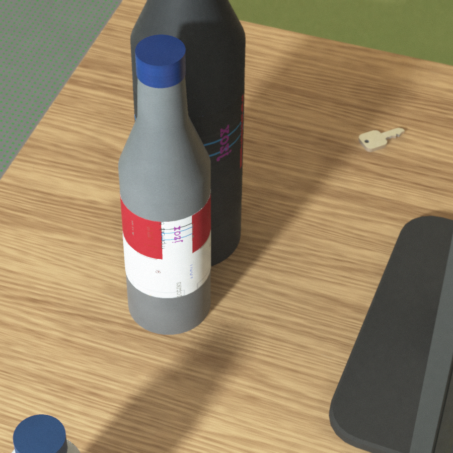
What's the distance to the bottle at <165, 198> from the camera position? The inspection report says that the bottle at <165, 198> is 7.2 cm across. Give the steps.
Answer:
Real size ≈ 7.2 cm, as given
Endpoints: (119, 184), (210, 184)
Apparent size = 210 − 119 = 91 px
Focal length ≈ 1270 px
Distance from the camera = focal length × real size / apparent size = 1270 × 7.2 / 91 = 100.5 cm
